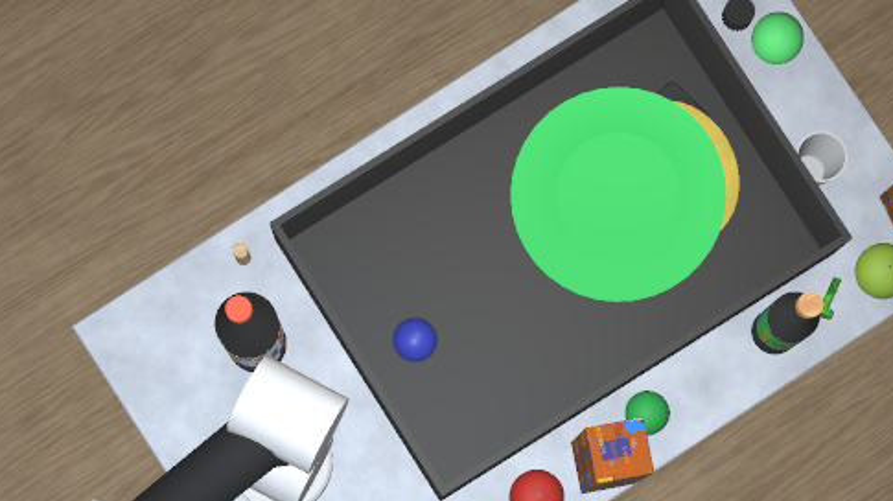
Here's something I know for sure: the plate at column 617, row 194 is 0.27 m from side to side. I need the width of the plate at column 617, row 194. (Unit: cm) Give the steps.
Actual size = 27.0 cm, as given
Answer: 27.0 cm
